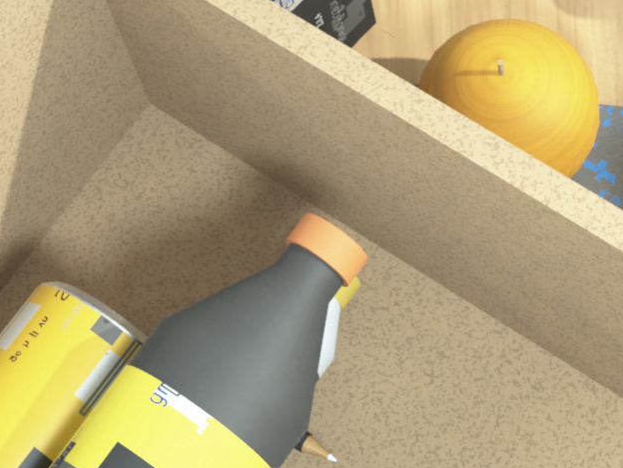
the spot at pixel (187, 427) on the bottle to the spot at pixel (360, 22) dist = 27 cm
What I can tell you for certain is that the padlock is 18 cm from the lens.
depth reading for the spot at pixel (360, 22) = 113 cm
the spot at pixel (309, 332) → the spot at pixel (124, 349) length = 8 cm
